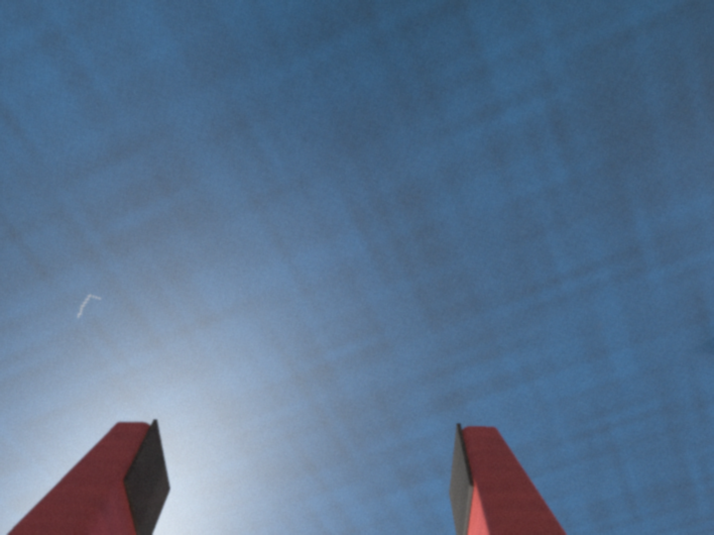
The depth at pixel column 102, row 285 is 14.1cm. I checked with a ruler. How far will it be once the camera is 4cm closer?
10.1cm
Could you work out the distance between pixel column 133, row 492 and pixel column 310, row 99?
8.3cm
